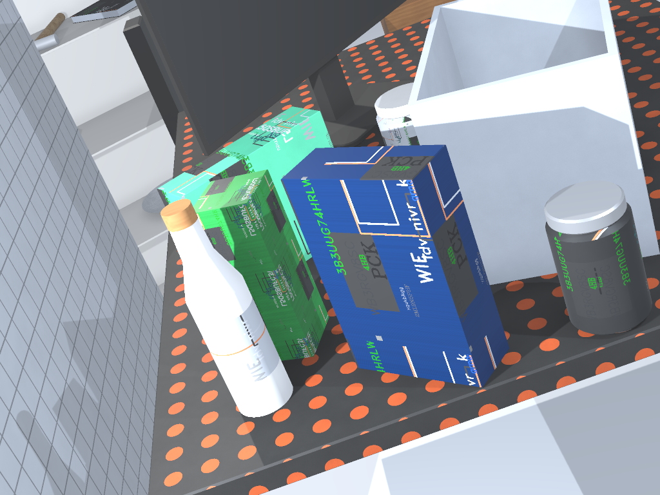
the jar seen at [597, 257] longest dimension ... 6 inches
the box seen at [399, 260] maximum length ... 9 inches
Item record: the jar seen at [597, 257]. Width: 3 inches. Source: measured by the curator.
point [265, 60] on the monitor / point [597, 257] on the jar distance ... 29 inches
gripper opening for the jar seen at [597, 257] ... 3 inches
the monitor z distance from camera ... 57 inches
